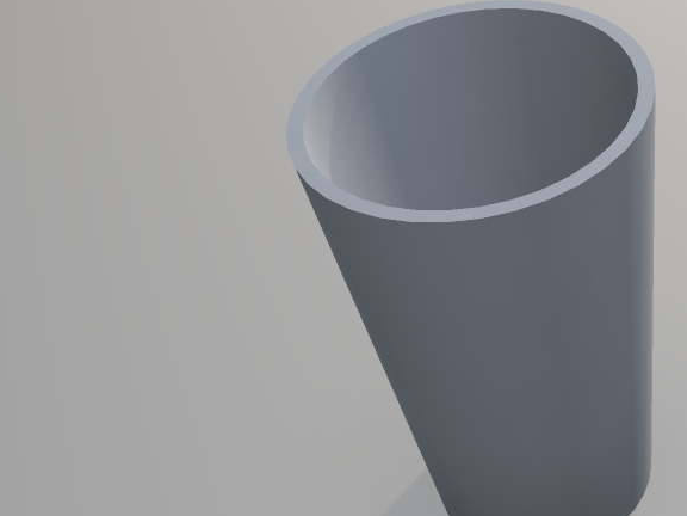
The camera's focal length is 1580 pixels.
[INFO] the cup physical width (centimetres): 5.6
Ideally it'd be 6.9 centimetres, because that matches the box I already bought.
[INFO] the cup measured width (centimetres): 5.6
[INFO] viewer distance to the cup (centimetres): 26.6
